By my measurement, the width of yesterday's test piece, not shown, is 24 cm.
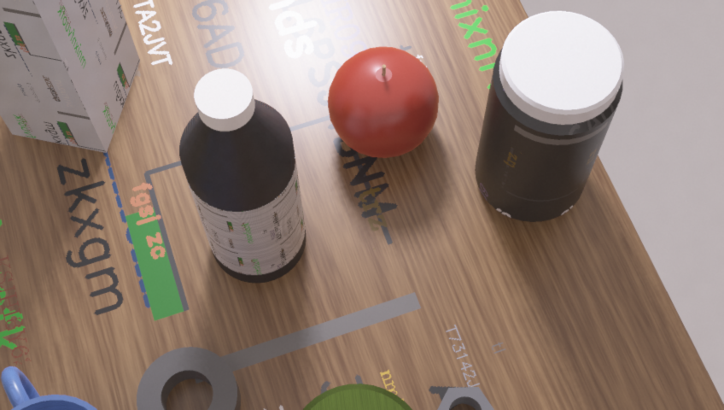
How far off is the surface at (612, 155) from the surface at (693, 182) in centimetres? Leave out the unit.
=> 14.1
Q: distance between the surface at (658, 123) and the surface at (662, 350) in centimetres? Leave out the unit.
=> 121.7
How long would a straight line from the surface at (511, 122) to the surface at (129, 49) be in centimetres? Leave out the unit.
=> 29.1
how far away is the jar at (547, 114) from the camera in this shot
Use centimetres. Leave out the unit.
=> 59
